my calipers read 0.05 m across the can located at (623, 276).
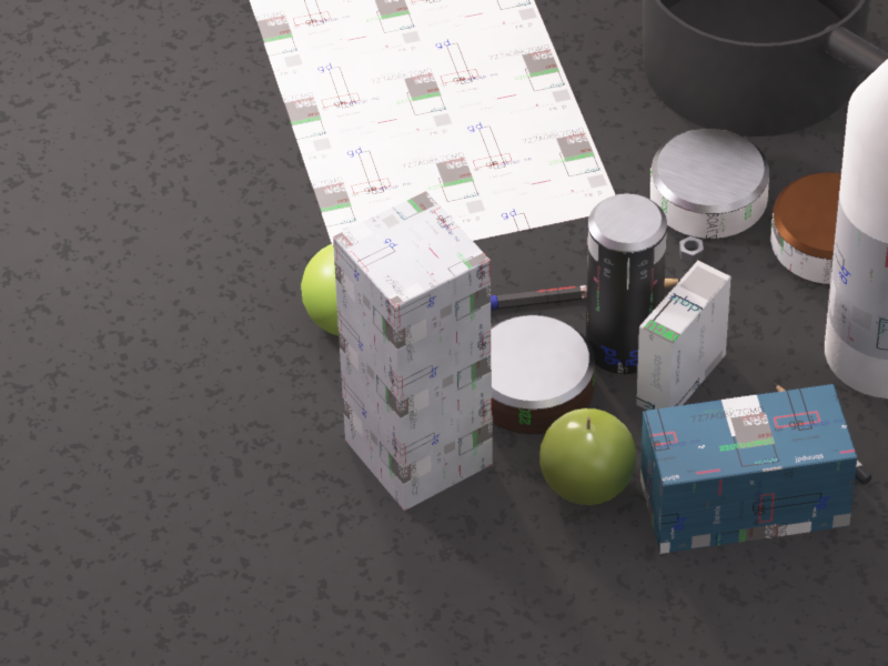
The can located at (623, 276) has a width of 0.05 m.
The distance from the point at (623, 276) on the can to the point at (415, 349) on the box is 0.18 m.
